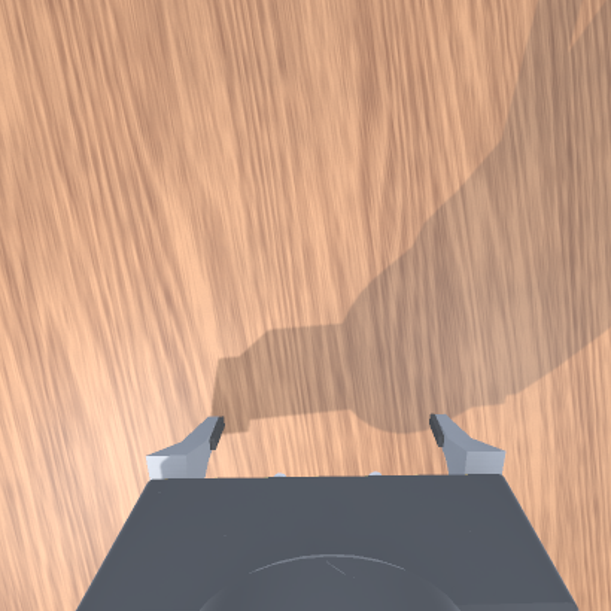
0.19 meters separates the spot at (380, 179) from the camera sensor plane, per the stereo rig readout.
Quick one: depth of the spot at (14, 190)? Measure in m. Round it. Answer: 0.18
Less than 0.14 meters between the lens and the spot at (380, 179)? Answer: nope
